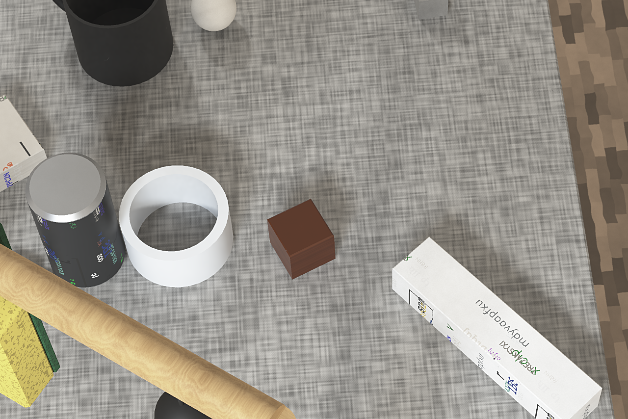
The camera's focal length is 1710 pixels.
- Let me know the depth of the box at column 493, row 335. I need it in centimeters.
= 139
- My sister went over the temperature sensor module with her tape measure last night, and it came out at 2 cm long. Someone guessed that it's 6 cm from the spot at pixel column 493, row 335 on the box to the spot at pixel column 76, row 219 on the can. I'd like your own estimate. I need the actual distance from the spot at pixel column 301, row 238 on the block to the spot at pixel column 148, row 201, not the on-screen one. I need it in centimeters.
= 15
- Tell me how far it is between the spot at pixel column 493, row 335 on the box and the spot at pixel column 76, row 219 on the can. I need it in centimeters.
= 35
